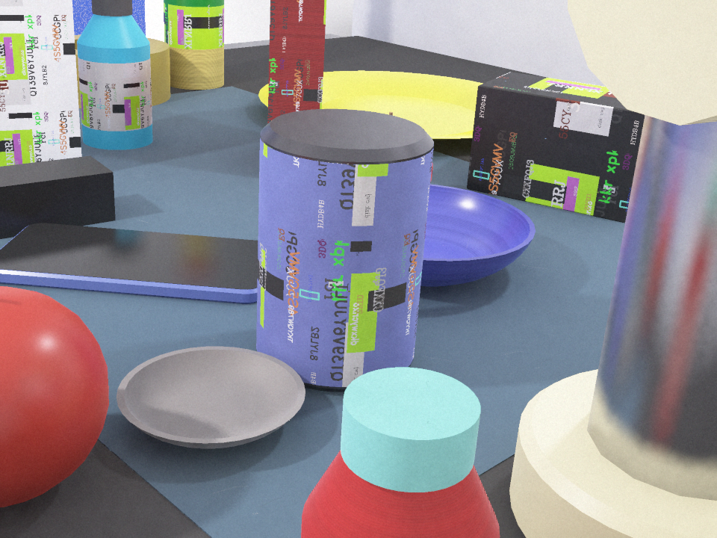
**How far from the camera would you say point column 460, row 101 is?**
922 mm

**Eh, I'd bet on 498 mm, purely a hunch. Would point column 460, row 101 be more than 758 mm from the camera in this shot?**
yes

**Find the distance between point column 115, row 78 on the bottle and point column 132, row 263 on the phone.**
252 mm

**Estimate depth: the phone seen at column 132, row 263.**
499 mm

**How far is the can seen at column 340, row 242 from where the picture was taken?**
372 mm

